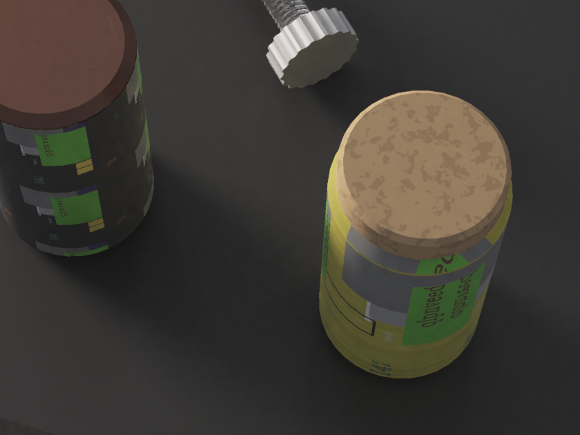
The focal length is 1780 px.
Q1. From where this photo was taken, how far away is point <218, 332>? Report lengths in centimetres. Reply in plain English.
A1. 73.2 cm.

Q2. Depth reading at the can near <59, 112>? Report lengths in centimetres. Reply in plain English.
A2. It's roughly 63.6 cm from the lens.

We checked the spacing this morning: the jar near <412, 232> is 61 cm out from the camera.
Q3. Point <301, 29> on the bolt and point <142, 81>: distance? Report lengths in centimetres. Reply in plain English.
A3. 7.9 cm

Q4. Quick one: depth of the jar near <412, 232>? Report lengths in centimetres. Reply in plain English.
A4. It's 61 cm away.

